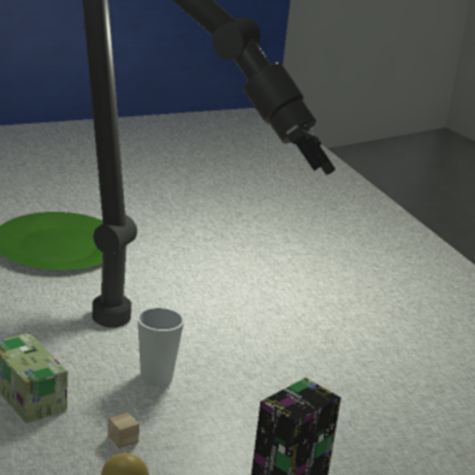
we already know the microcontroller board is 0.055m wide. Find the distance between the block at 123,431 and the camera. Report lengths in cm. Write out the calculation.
Real span ≈ 4.9 cm
Endpoints: (107, 435), (138, 425)
Span in pixels = √((138 - 107)² + (435 - 425)²) = 33 px
Focal length ≈ 1130 px
Distance from the camera = focal length · real span / span in pixels = 1130 · 4.9 / 33 = 167.8 cm
